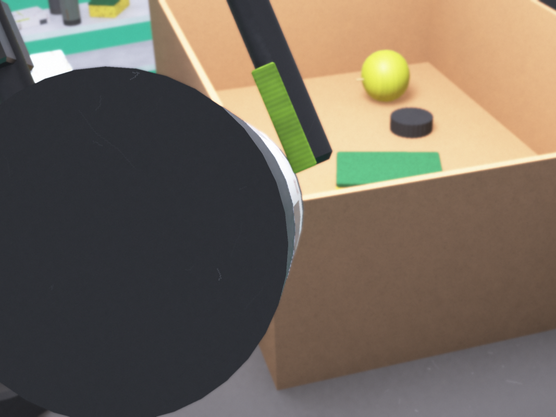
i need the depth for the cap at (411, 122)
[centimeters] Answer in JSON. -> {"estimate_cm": 105}
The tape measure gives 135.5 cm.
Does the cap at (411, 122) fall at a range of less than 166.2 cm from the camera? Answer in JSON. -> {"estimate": true}
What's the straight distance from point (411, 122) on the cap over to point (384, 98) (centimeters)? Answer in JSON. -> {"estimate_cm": 11.5}
